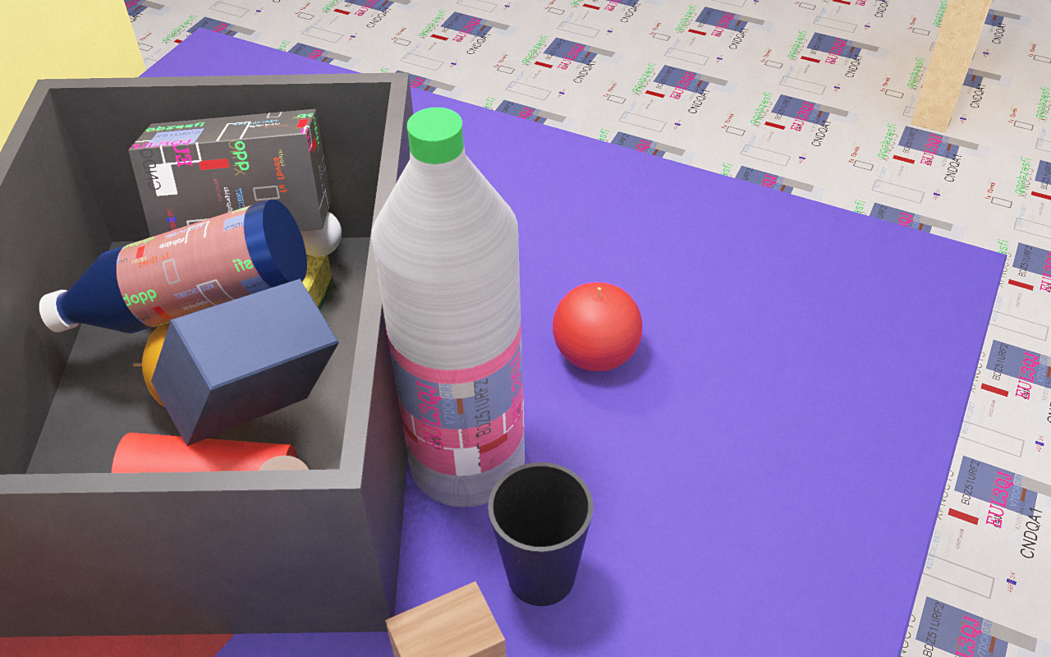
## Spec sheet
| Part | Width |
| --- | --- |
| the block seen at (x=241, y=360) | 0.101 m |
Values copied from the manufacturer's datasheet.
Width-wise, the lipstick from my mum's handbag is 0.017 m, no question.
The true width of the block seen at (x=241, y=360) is 0.101 m.
